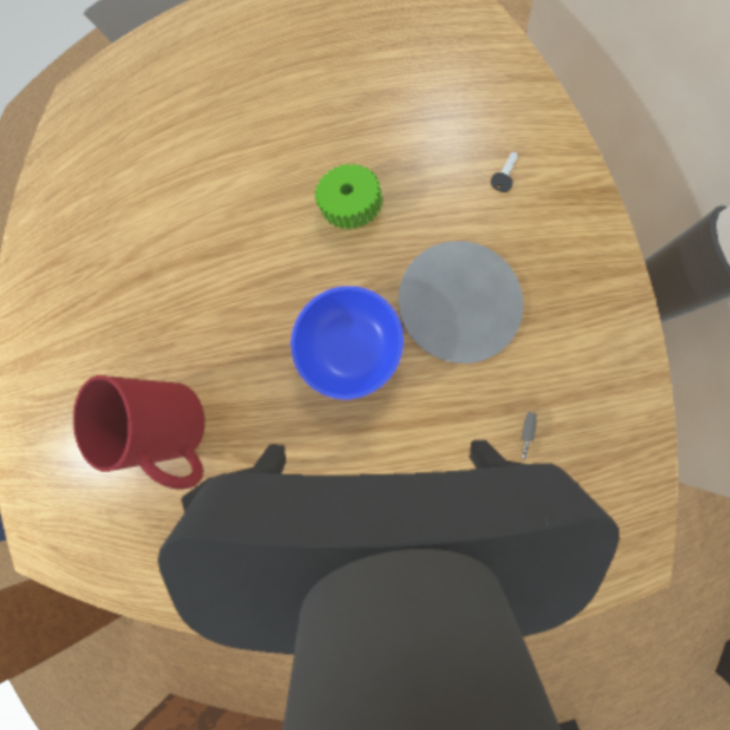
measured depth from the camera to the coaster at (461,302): 10.5 inches
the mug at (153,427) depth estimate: 8.8 inches
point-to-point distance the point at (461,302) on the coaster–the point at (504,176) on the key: 4.9 inches
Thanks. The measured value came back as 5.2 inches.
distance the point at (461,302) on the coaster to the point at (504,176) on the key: 5.2 inches
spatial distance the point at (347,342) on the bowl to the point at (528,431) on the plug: 6.3 inches
